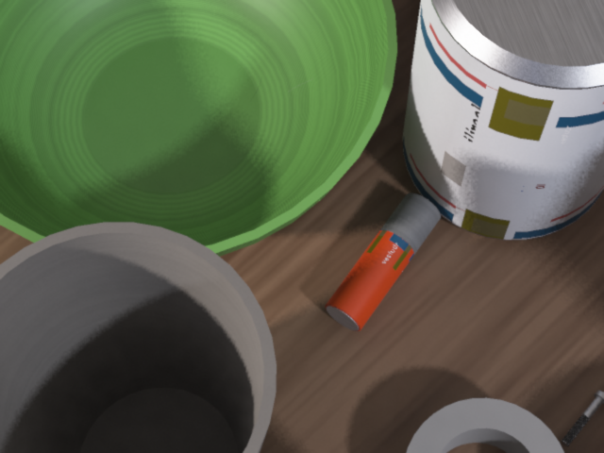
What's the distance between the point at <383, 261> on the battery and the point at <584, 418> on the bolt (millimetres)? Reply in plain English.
Estimated: 82 mm.

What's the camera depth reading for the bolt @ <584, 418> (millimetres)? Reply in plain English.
Roughly 373 mm from the viewpoint.

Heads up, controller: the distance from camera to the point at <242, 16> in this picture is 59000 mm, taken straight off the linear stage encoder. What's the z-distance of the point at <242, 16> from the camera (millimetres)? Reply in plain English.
It looks closer to 432 mm, so I'd double-check that 59000 mm.

